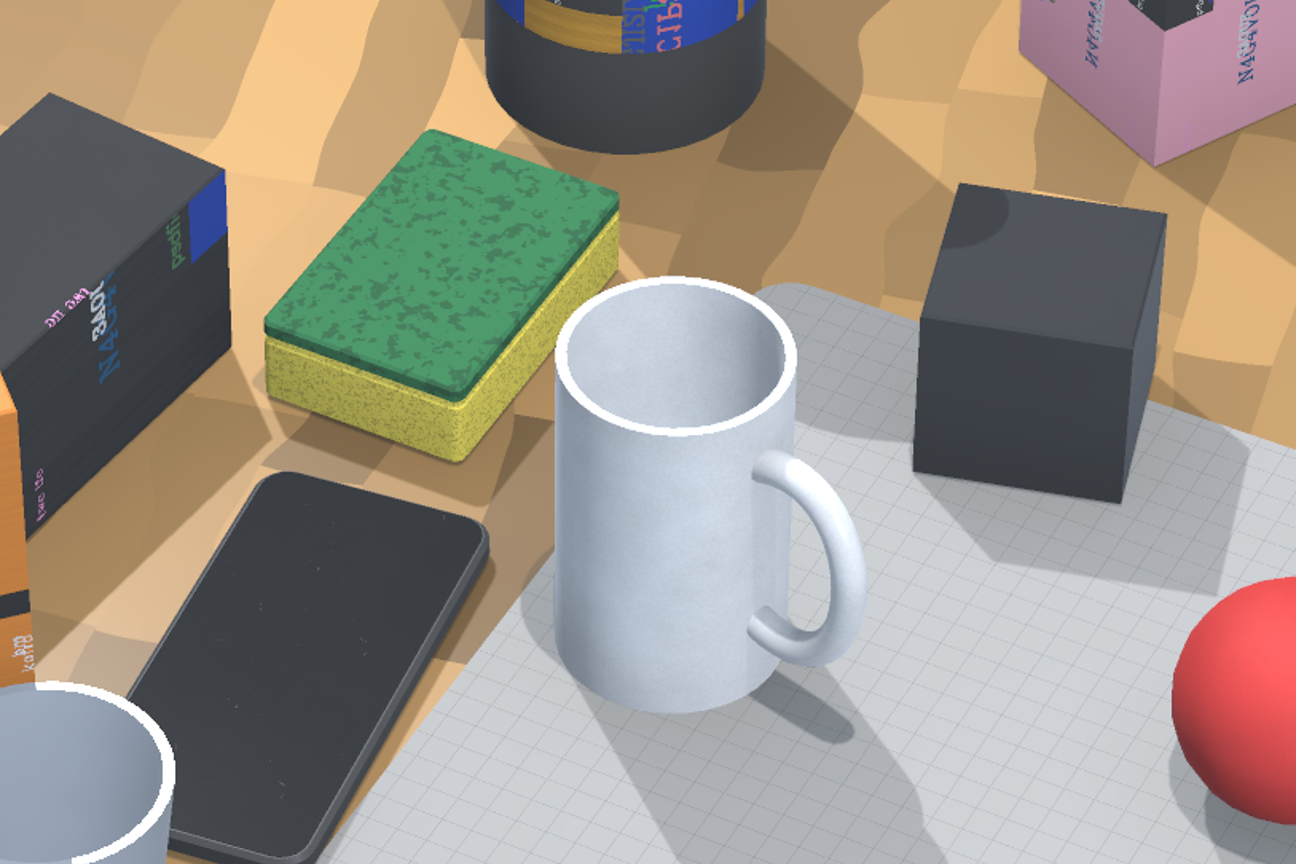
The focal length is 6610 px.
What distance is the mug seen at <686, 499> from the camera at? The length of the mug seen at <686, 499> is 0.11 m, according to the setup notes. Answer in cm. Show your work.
Actual span = 11.0 cm (from the question)
Edges: (710, 281), (710, 708)
Apparent span = 708 − 281 = 427 px
Depth = focal length × actual span / apparent span = 6610 × 11.0 / 427 = 170.3 cm
